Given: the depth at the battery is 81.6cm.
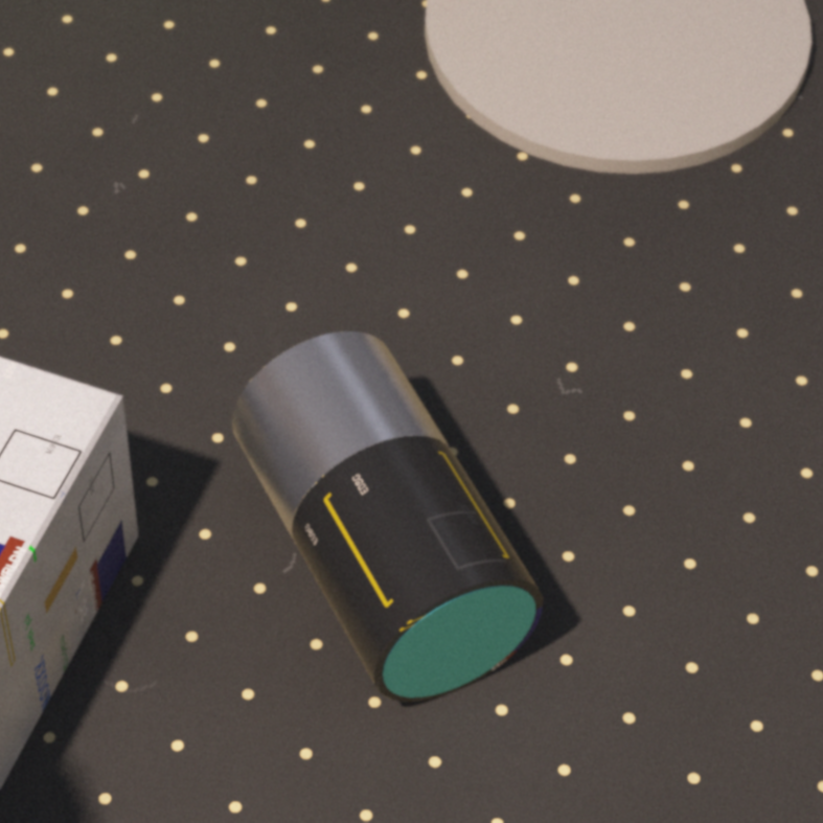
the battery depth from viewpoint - 81.6cm.
